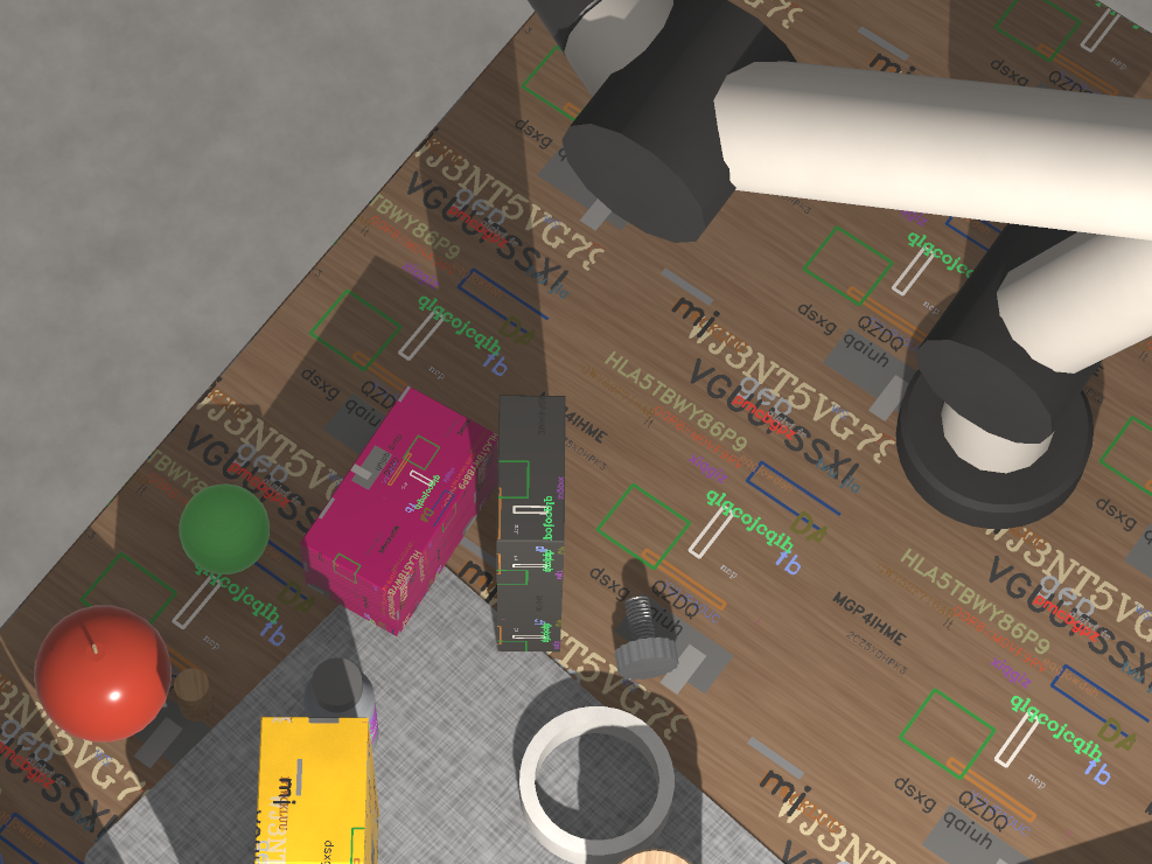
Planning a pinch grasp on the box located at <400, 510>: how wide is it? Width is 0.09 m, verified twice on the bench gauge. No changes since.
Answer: 0.09 m
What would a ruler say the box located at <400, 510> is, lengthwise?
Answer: 0.14 m
